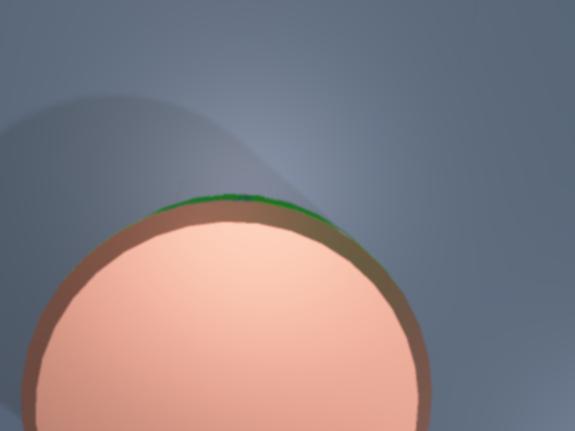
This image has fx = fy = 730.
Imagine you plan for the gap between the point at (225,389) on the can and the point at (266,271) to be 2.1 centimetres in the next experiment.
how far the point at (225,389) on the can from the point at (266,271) The 3D distance between the point at (225,389) on the can and the point at (266,271) comes to 2.6 centimetres.
